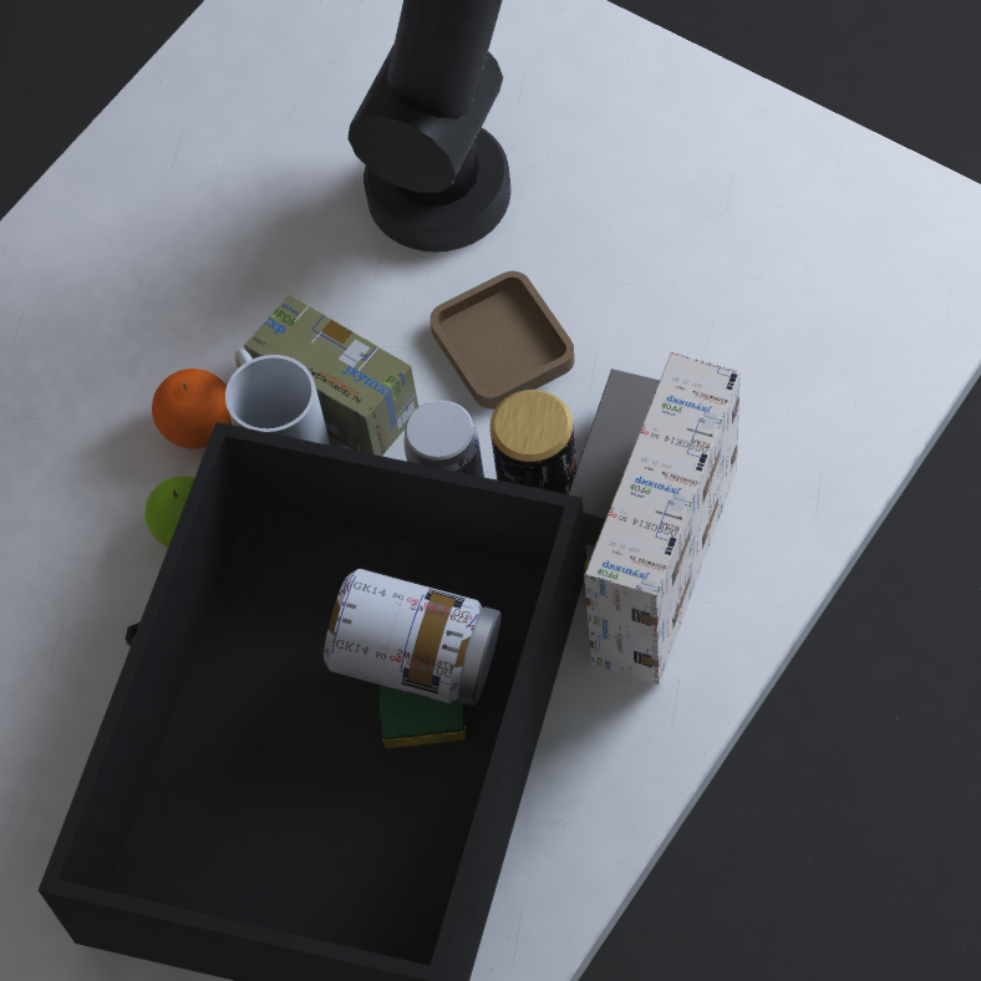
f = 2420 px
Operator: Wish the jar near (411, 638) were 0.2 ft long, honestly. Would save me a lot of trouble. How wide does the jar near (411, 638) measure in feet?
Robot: ~0.3 ft
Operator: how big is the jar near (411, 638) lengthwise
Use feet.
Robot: ~0.4 ft
